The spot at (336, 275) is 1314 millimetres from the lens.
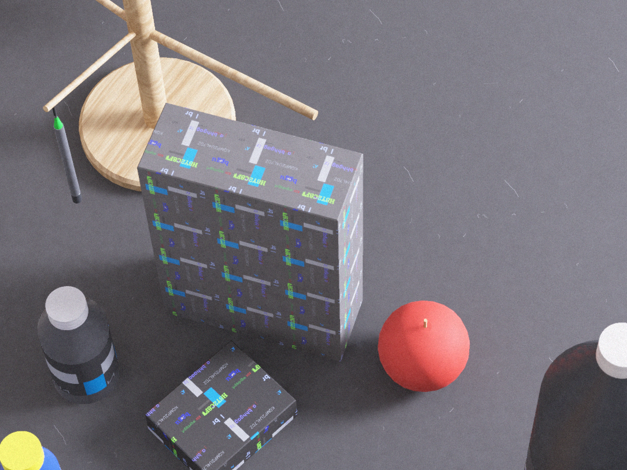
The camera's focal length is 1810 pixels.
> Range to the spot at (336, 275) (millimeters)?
1314 millimetres from the camera.
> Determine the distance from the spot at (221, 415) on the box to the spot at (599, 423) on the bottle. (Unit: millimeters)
I get 360 millimetres.
